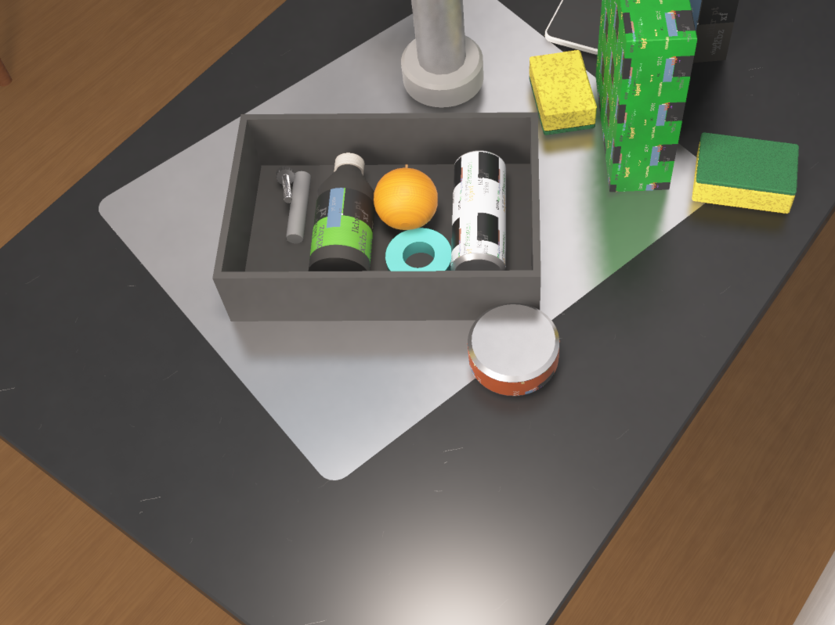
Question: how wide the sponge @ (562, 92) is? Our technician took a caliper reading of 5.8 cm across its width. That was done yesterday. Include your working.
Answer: Actual size ~ 5.8 cm (from the question)
Answer: 5.8 cm
